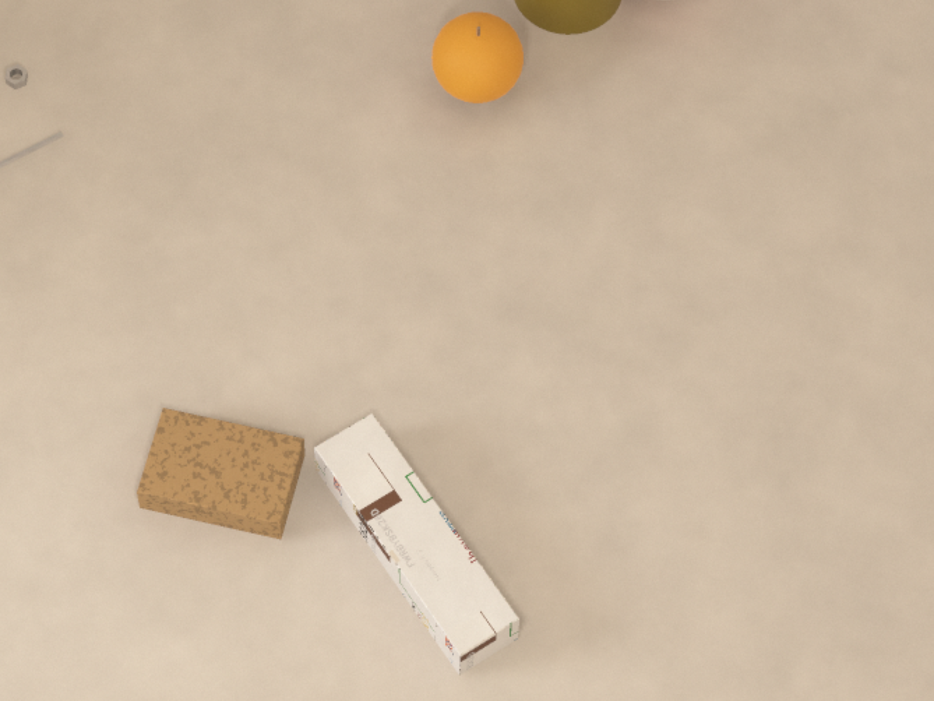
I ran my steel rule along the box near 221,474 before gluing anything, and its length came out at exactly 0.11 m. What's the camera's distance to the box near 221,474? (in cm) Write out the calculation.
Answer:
Physical size: about 11.0 cm, as given
Edges: (148, 456), (295, 489)
Size in pixels = sqrt((295 - 148)^2 + (489 - 456)^2) = 151 px
Focal length: about 3120 px
Depth = focal length * physical size / size in pixels = 3120 * 11.0 / 151 = 227.3 cm
